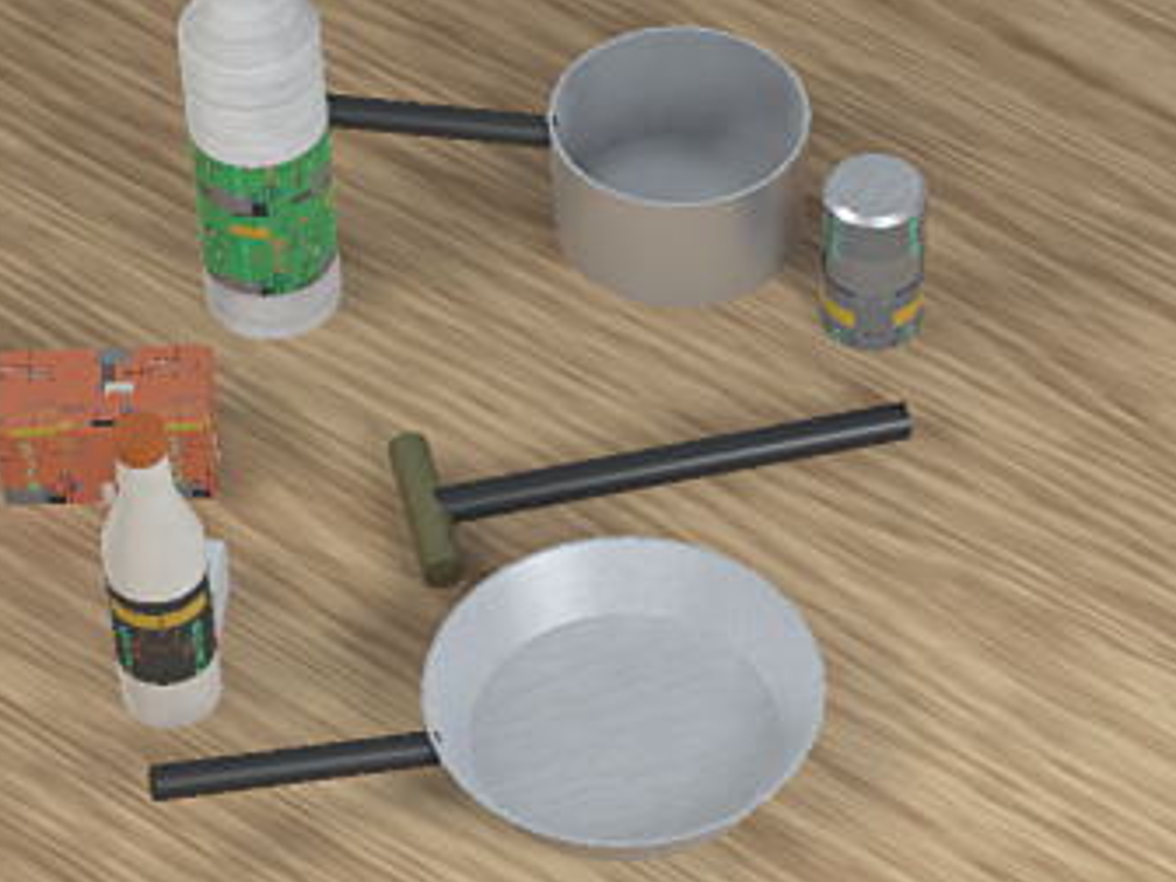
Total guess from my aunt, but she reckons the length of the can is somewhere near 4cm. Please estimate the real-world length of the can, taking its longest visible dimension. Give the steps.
Distance ≈ 309.8 cm
Edge pixels: (870, 351), (876, 156)
Apparent span = √((876 - 870)² + (351 - 156)²) = 195 px
Focal length ≈ 4850 px
True span = distance · apparent span / focal length = 309.8 · 195 / 4850 = 12.5 cm
